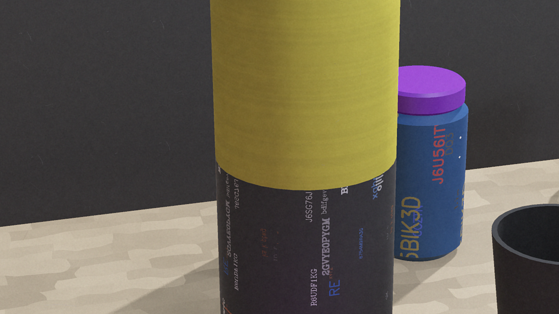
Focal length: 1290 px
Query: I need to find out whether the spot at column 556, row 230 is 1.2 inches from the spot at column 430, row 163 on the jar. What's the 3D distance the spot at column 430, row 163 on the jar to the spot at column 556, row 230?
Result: 4.9 inches
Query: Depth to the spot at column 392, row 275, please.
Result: The camera is 25.3 inches from the spot at column 392, row 275.
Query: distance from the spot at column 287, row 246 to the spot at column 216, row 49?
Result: It comes to 3.8 inches.
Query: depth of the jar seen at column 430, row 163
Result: I'd say 32.3 inches.
